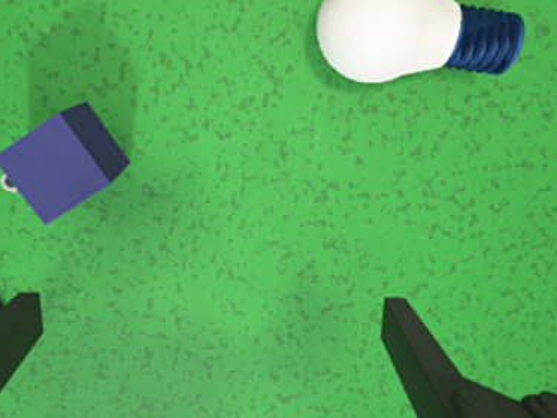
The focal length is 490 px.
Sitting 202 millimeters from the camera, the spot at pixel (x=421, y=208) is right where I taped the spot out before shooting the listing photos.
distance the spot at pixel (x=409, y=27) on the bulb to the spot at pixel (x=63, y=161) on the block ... 118 millimeters.
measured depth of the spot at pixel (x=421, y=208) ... 202 millimeters.
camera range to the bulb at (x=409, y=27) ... 143 millimeters.
